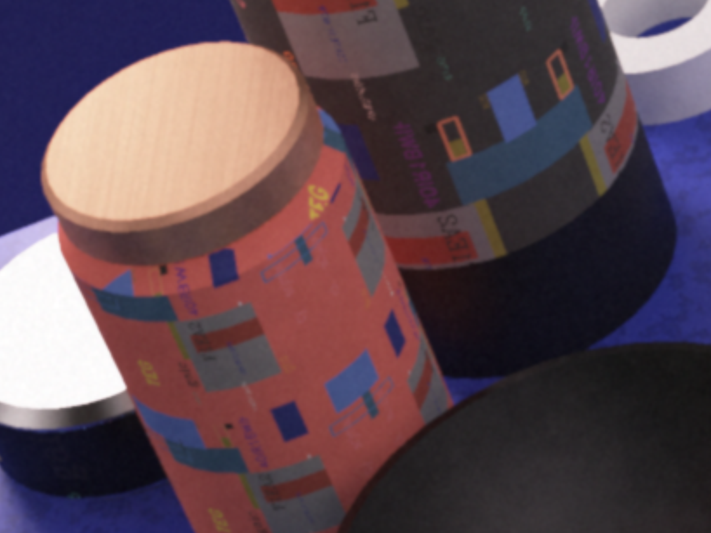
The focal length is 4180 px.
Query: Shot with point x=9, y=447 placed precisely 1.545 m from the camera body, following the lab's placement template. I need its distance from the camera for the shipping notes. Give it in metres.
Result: 1.545
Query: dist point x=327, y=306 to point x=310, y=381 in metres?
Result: 0.027
